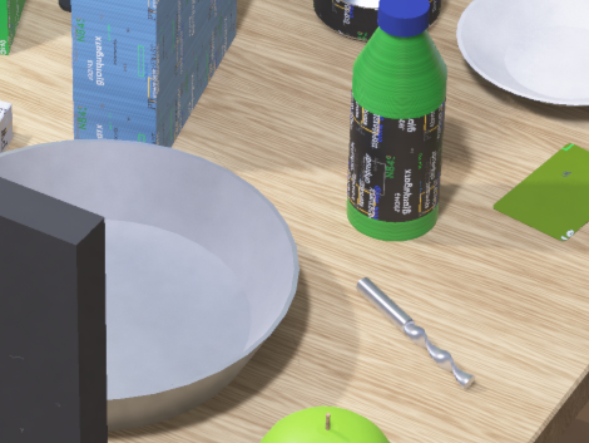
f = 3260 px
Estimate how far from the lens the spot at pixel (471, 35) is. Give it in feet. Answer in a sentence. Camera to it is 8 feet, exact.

In camera coordinates, the spot at pixel (471, 35) has a depth of 8 feet.

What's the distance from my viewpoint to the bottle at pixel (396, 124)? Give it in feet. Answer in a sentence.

The distance from the camera to the bottle at pixel (396, 124) is 7.3 feet.

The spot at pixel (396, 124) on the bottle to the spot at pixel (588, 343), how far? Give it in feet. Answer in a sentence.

Taking depth into account, the spot at pixel (396, 124) on the bottle and the spot at pixel (588, 343) are 0.6 feet apart.

